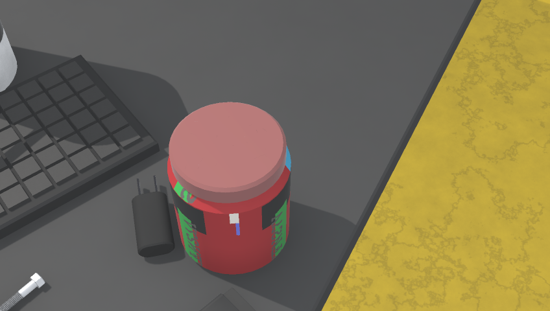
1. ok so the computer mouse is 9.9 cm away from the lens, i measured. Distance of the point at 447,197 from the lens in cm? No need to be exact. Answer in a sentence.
In camera coordinates, the point at 447,197 has a depth of 148 cm.
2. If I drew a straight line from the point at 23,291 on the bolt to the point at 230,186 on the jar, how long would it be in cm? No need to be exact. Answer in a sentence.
As the crow flies, the point at 23,291 on the bolt to the point at 230,186 on the jar is 17 cm.
